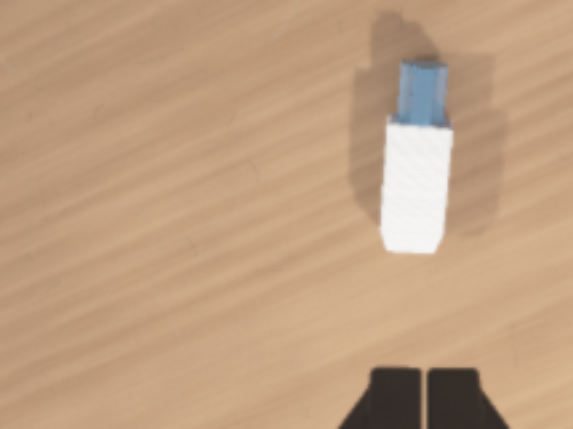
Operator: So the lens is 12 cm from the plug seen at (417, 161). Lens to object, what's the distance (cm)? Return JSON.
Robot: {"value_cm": 12}
